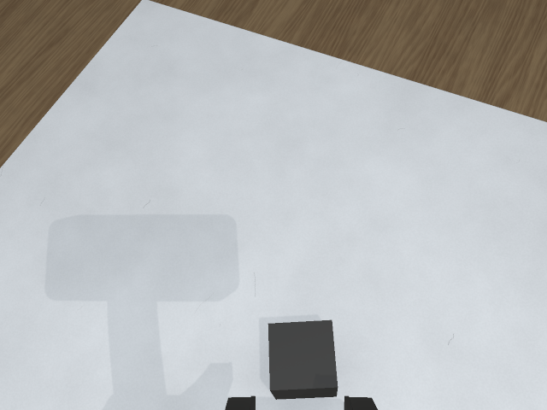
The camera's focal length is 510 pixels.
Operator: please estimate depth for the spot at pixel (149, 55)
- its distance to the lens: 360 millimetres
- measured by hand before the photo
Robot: Based on your figure, 360 millimetres.
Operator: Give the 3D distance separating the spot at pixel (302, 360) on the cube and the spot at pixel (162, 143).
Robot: I get 166 millimetres.
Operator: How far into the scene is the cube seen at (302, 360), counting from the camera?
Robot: Depth: 225 millimetres.
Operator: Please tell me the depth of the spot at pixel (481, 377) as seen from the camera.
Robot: 242 millimetres.
